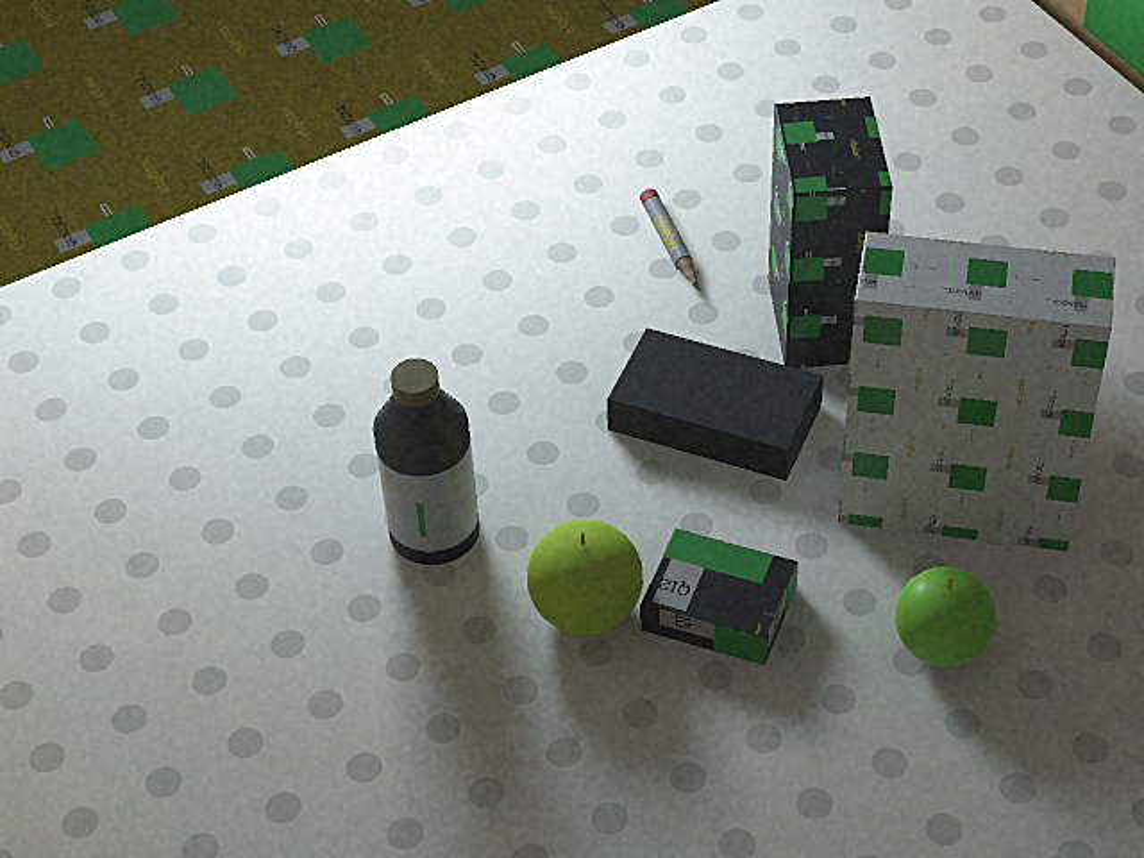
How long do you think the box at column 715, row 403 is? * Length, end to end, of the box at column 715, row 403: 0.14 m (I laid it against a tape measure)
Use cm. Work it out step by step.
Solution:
Physical size = 14.0 cm (as stated)
Answer: 14.0 cm
